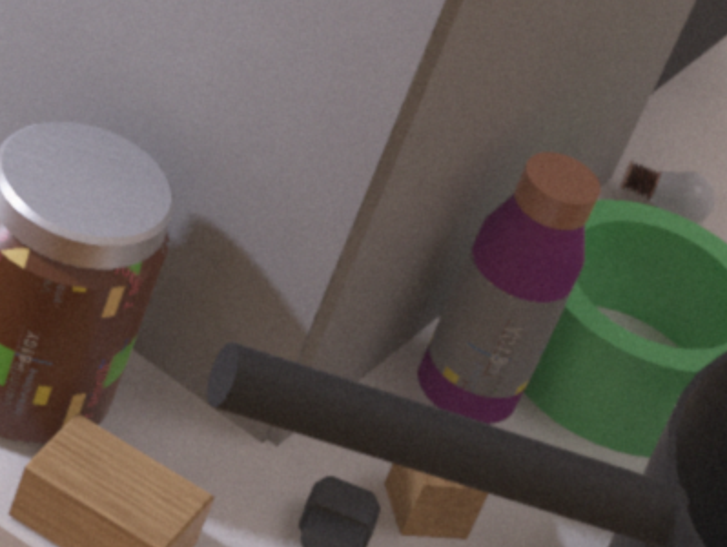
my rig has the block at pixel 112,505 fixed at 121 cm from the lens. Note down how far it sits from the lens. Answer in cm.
121 cm
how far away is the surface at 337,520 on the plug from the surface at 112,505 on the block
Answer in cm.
10 cm
